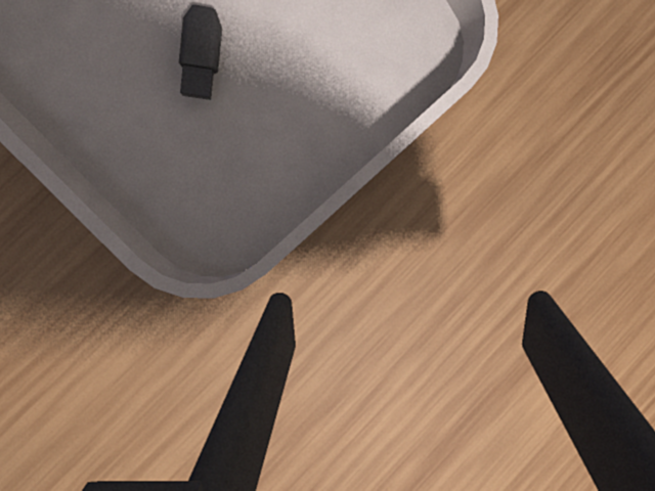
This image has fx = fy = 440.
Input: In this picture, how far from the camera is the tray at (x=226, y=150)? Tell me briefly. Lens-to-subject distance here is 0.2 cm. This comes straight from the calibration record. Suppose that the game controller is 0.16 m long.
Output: 0.2 cm can't be right. It looks like about 0.203 m.
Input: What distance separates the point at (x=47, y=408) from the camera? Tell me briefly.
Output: Looks like 0.206 m.
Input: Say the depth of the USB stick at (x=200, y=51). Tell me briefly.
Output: That's 0.191 m.
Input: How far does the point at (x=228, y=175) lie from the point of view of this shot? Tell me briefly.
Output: It's 0.203 m away.
